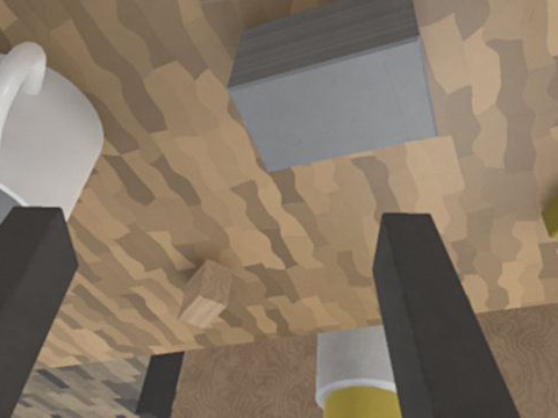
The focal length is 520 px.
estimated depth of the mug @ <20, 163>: 22 cm.
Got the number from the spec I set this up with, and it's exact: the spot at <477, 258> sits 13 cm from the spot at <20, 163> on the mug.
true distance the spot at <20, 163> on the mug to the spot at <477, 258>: 13 cm.
